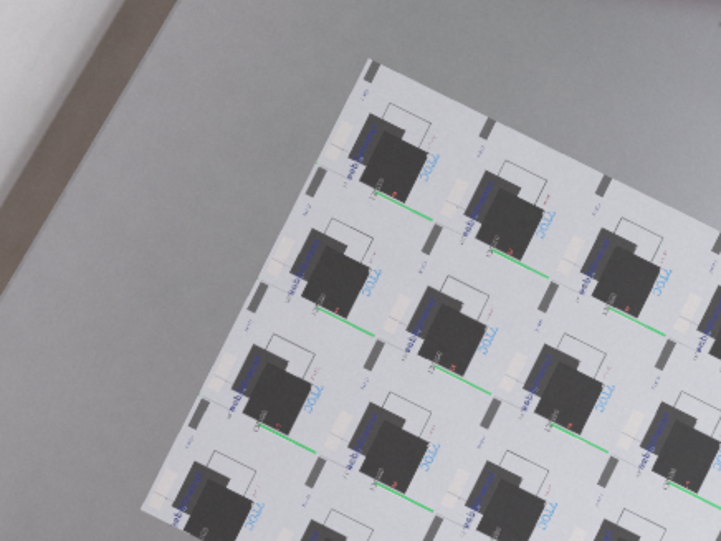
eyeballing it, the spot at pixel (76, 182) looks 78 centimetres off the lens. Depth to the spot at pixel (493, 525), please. approx. 92.7 centimetres
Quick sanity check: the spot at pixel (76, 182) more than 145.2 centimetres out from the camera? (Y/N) N
